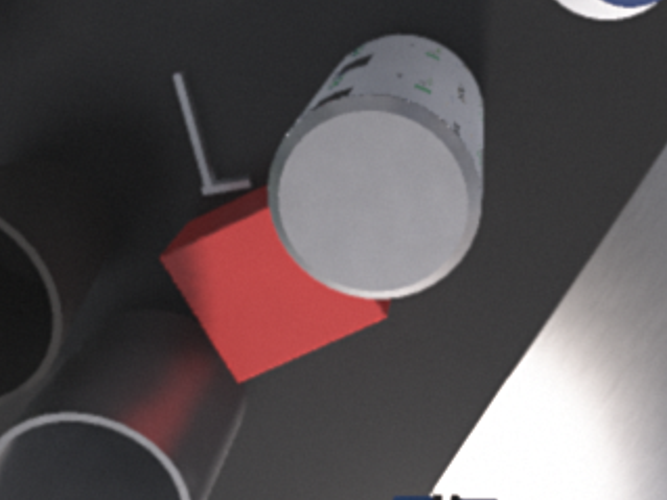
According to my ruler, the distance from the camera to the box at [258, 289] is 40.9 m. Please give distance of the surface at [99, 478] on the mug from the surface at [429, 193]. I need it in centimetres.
24.8 centimetres

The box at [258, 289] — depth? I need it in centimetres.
About 40.9 centimetres, going by the photo. Is 40.9 m a typo?

